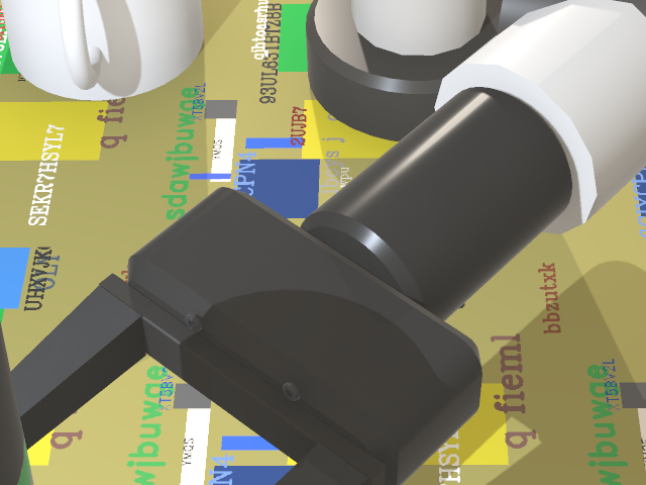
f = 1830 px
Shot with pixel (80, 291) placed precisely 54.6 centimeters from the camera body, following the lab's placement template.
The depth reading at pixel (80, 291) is 54.6 centimeters.
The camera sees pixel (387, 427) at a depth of 33 centimeters.
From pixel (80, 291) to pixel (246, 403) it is 21.1 centimeters.
